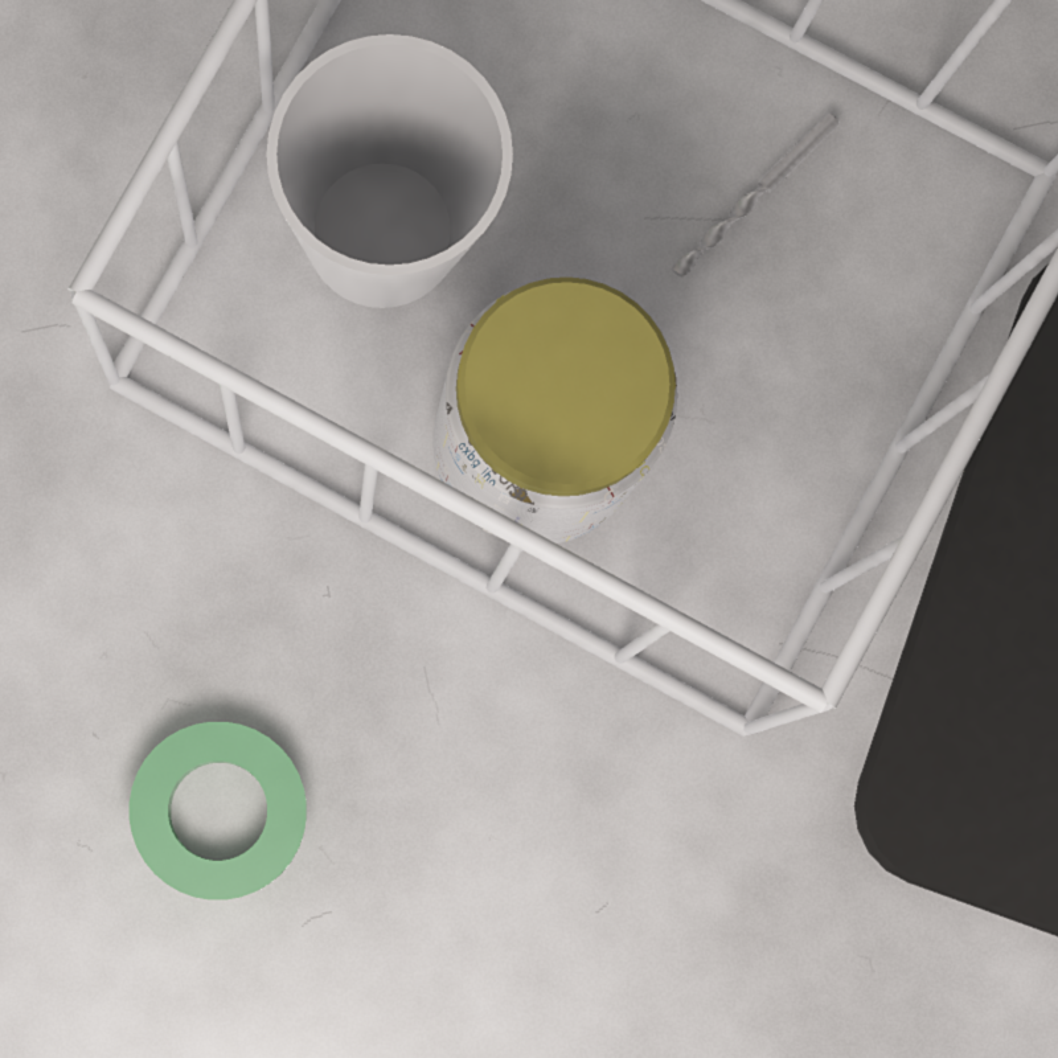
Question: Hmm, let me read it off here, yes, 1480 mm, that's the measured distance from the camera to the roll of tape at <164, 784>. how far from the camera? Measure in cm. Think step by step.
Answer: Distance from the camera = 148.0 cm (from the question)
There's nothing to calculate: the depth is 148.0 cm.
